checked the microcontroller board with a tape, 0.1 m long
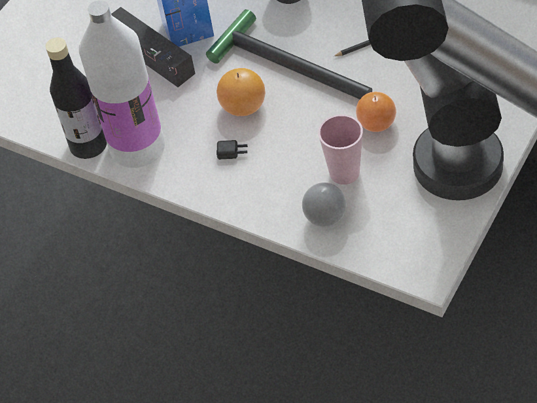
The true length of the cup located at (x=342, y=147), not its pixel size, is 0.11 m.
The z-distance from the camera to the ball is 2.06 m.
